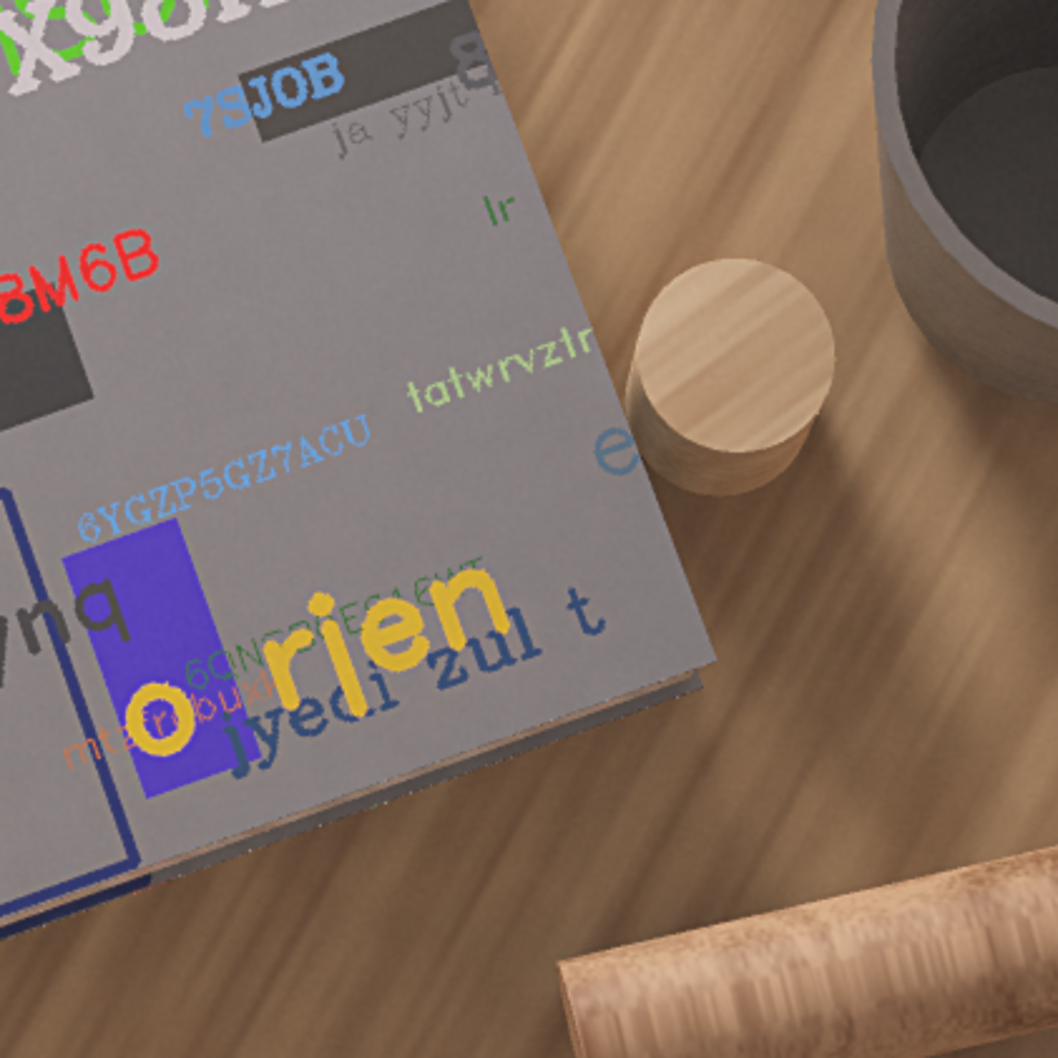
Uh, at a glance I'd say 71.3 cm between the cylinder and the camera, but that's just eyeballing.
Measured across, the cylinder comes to 2.7 cm.
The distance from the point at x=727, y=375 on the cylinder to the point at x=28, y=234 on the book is 10.2 cm.
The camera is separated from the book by 69.3 cm.
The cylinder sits 68.1 cm from the camera.
